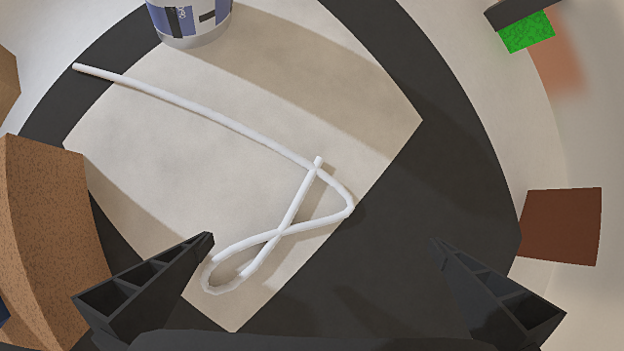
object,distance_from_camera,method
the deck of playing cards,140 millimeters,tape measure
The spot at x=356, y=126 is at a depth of 182 millimeters.
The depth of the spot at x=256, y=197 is 153 millimeters.
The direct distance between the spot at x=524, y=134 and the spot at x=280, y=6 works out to 2565 millimeters.
